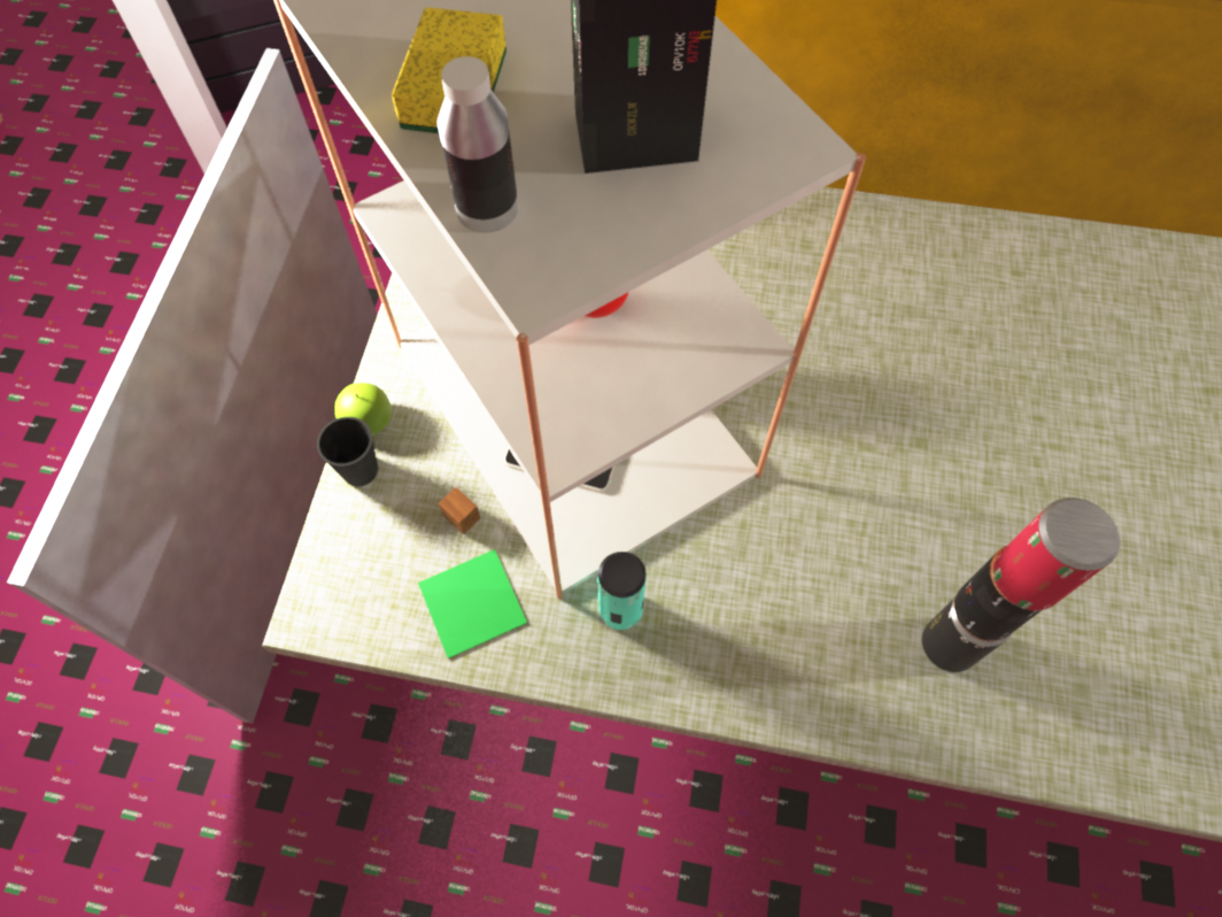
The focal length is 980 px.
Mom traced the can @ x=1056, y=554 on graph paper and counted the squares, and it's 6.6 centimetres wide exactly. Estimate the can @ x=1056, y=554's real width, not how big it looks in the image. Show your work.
Real span: about 6.6 cm (as stated)
There's nothing to calculate: the width is 6.6 cm.
